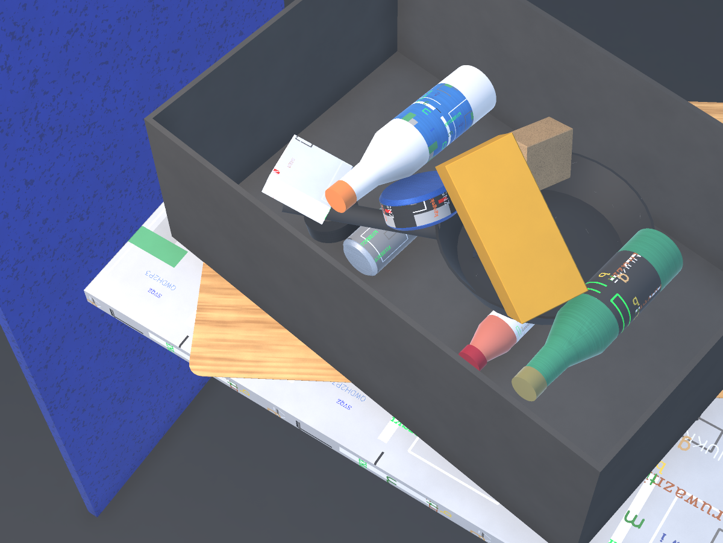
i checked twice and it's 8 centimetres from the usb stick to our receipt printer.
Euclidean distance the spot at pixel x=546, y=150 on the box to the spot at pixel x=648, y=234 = 16 centimetres
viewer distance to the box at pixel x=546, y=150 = 149 centimetres
